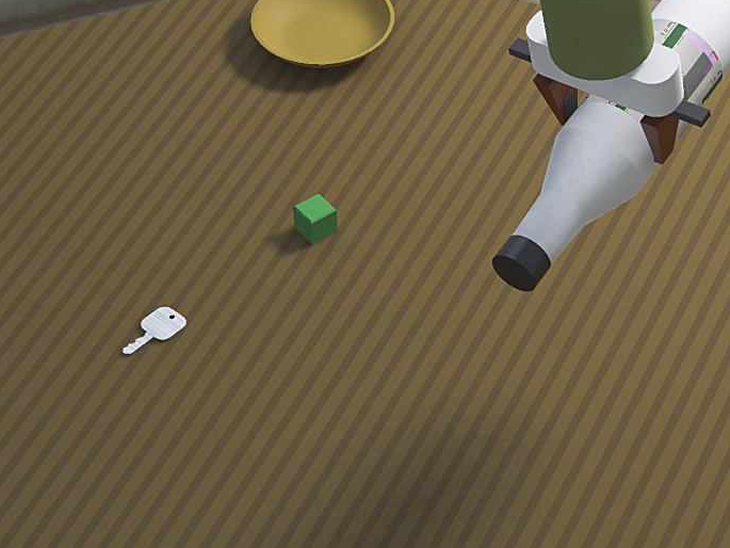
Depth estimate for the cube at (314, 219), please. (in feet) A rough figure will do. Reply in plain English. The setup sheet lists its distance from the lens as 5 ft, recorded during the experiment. 5 ft.
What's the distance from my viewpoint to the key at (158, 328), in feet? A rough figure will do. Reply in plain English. The camera is 5 ft from the key at (158, 328).
